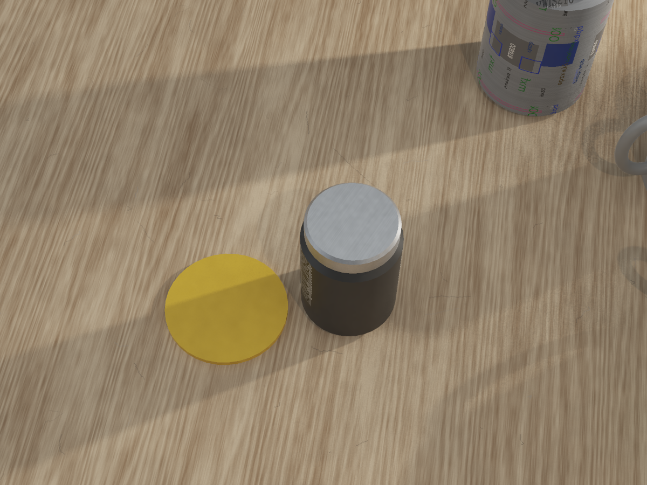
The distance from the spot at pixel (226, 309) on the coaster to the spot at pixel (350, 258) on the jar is 13.2 cm.
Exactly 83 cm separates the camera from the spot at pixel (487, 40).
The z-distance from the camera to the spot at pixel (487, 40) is 83 cm.
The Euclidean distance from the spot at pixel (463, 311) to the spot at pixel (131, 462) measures 25.6 cm.
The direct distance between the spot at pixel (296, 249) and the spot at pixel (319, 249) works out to 12.2 cm.
